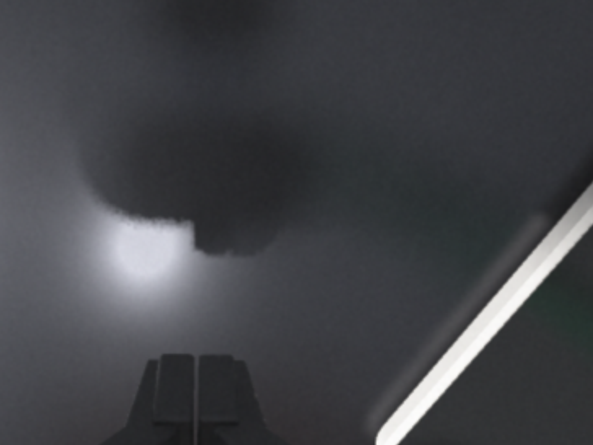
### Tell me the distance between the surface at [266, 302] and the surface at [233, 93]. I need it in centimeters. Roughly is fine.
6 centimetres

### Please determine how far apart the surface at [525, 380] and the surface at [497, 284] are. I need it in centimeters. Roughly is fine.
3 centimetres

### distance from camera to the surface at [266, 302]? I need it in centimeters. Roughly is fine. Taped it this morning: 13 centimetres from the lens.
13 centimetres

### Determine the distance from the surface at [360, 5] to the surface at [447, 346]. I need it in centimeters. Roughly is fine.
9 centimetres

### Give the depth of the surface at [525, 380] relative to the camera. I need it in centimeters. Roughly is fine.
14 centimetres

